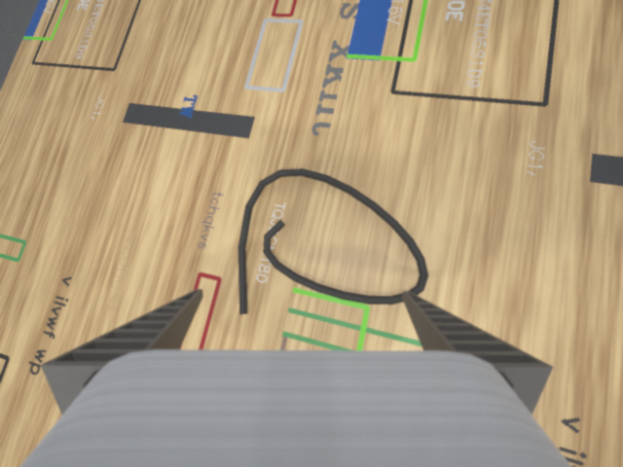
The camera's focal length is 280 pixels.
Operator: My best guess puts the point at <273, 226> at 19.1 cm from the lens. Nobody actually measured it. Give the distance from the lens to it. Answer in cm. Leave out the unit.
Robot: 22.6
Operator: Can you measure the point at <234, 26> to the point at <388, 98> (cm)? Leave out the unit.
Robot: 16.7
